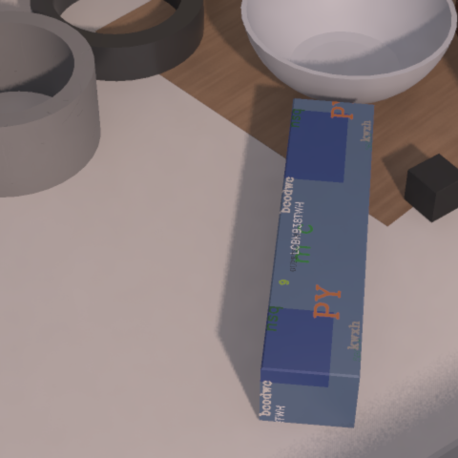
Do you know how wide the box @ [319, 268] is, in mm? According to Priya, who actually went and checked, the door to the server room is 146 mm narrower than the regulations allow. 42 mm
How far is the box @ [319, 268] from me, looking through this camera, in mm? 603 mm
